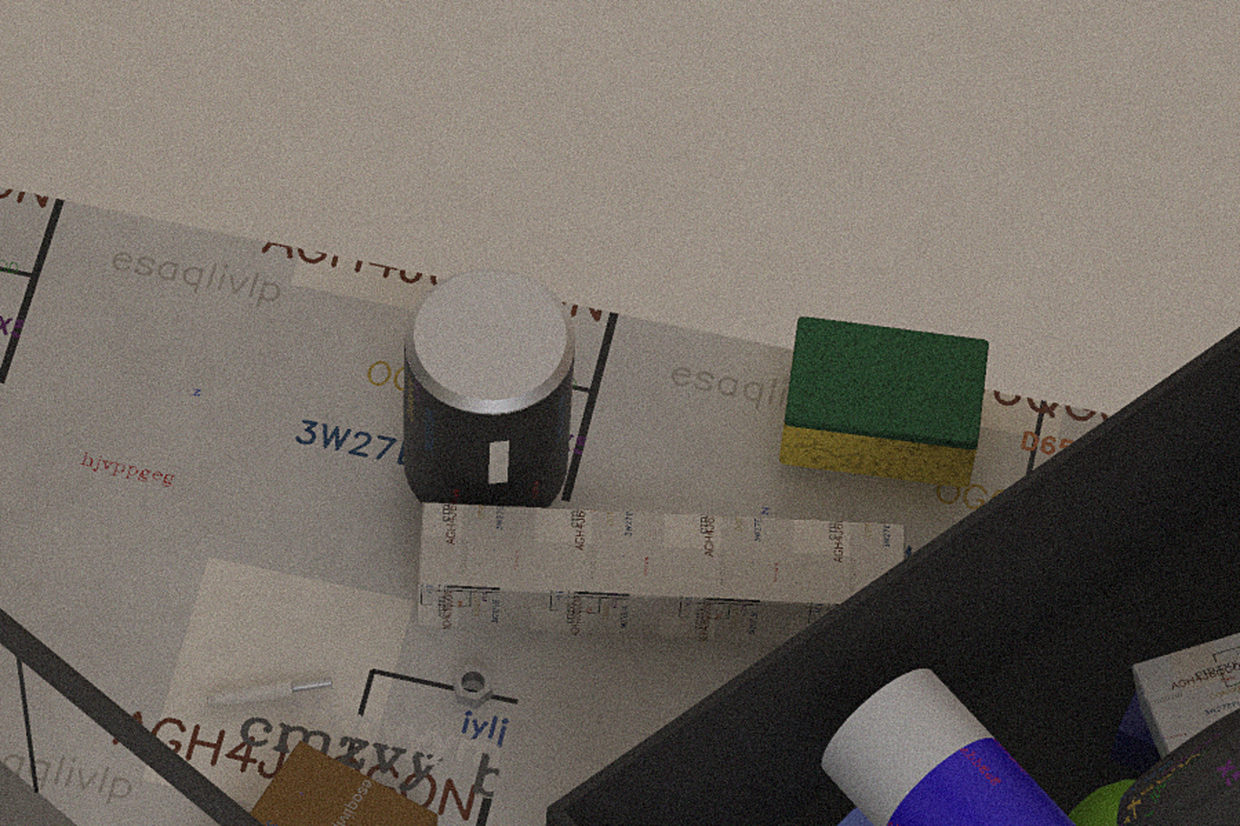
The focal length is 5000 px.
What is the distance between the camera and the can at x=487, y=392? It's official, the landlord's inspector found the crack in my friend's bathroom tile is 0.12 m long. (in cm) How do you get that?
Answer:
Physical size ≈ 10.6 cm
Opposite edges: (487, 503), (490, 269)
Size in pixels = √((490 − 487)² + (503 − 269)²) = 234 px
Distance = focal length × physical size / size in pixels = 5000 × 10.6 / 234 = 226.5 cm
